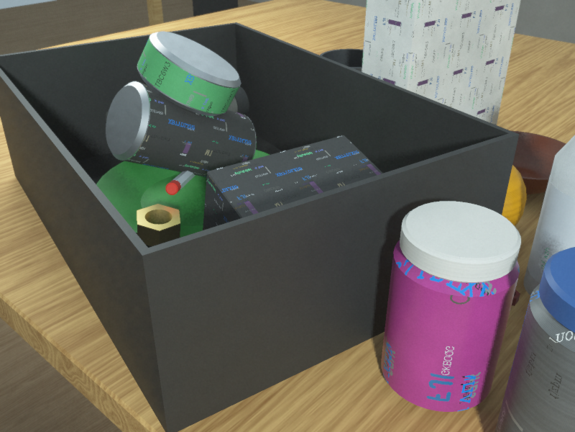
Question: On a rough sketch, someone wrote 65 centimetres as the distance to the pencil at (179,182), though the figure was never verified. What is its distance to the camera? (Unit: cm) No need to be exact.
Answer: 49 centimetres

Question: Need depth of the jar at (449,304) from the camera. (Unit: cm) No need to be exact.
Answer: 30 centimetres

